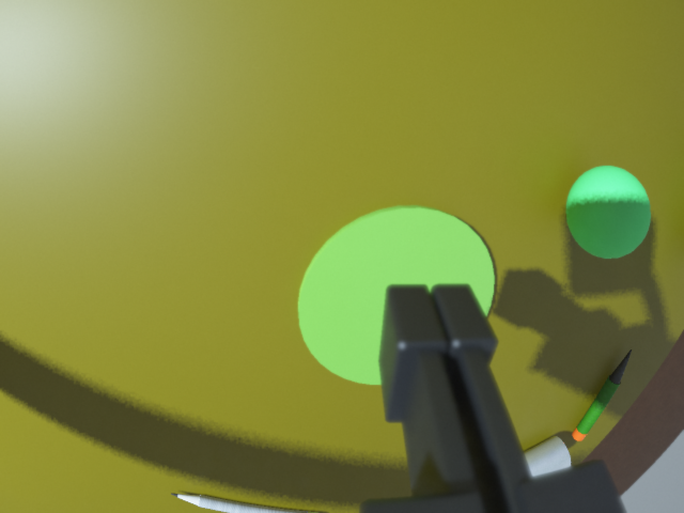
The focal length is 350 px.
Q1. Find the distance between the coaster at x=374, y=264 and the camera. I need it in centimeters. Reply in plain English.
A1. Roughly 14.3 centimeters from the viewpoint.

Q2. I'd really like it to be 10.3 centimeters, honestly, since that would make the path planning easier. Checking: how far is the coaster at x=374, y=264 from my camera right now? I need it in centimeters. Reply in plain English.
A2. That's 14.3 centimeters.

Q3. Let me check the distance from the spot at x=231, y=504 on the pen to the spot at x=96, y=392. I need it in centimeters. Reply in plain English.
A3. Approximately 12.7 centimeters.

